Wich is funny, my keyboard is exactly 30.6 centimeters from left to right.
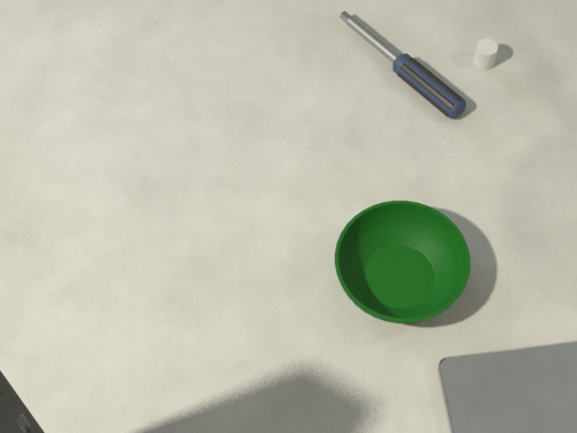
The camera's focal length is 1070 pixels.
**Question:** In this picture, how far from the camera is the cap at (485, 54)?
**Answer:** 97.6 centimeters

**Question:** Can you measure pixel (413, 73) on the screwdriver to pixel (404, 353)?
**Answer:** 26.5 centimeters

